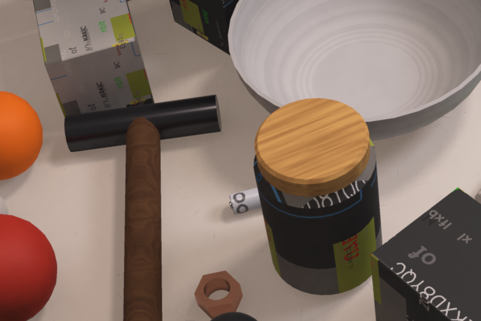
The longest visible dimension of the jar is 125 millimetres.
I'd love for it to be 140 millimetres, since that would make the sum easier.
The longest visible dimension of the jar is 125 millimetres.
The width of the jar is 69 millimetres.
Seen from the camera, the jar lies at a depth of 640 millimetres.
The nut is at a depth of 731 millimetres.
